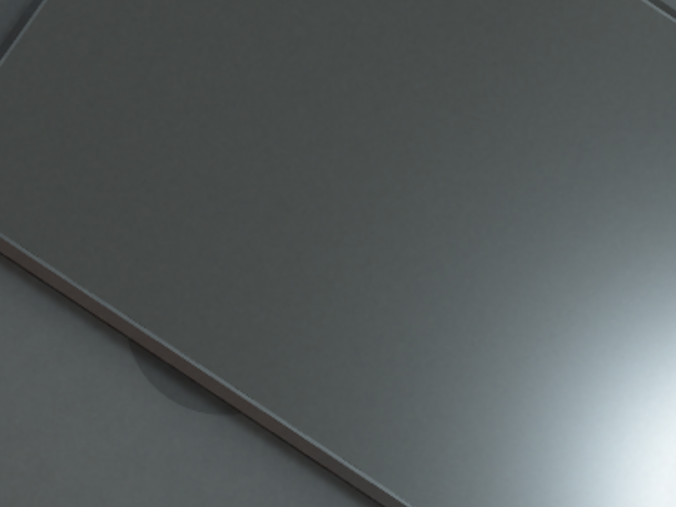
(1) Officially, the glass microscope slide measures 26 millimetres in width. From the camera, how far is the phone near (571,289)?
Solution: 305 millimetres or so.
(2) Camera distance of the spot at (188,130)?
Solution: 307 millimetres or so.
